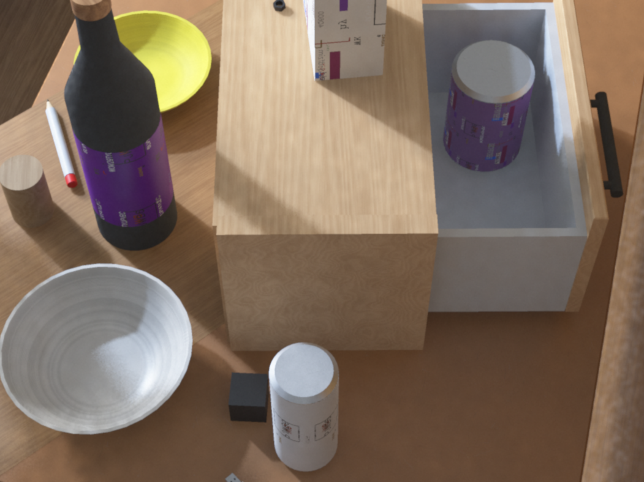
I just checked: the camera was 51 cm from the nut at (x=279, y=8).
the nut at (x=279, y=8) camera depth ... 51 cm
